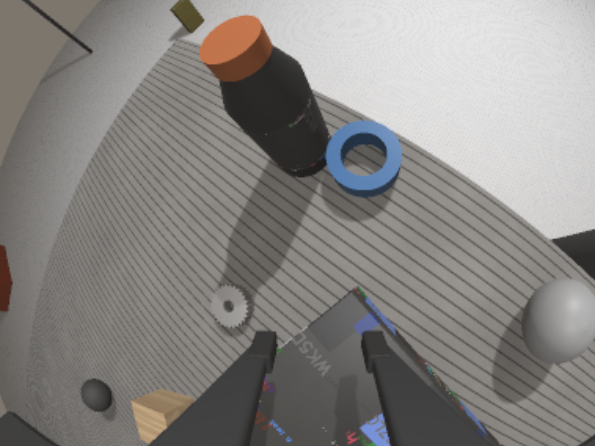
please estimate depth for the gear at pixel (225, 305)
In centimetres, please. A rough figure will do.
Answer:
20
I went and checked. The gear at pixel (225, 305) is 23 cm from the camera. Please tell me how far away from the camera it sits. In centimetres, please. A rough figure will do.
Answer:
23
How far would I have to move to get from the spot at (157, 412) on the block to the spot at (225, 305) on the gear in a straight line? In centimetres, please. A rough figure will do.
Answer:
13
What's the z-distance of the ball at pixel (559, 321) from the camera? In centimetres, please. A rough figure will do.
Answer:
11
